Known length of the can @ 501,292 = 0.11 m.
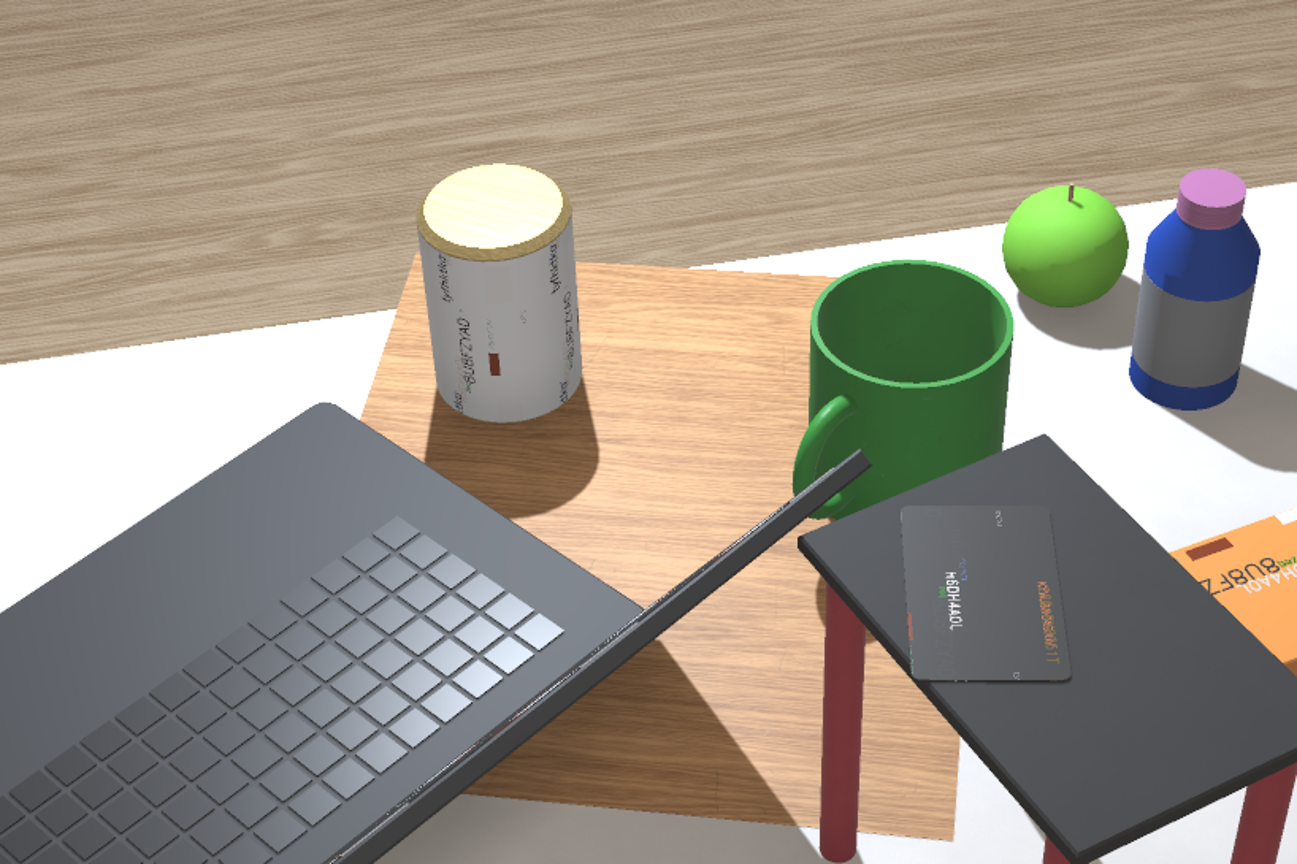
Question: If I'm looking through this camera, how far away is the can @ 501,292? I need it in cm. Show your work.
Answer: Actual size: about 11.0 cm (your figure)
Endpoints: (487, 165), (519, 423)
Size in the image = sqrt((519 - 487)^2 + (423 - 165)^2) = 260 px
Focal length: about 2410 px
Depth = focal length * actual size / size in the image = 2410 * 11.0 / 260 = 102.0 cm
